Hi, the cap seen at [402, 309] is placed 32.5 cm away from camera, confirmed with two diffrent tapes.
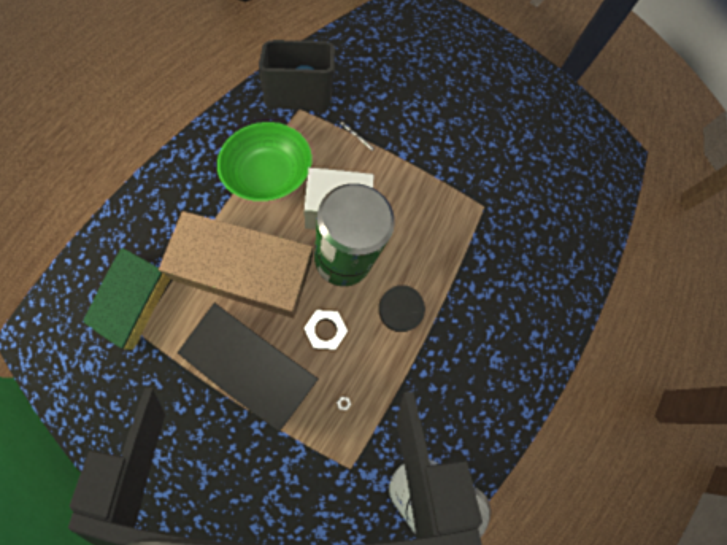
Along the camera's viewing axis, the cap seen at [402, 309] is 32.5 cm out.
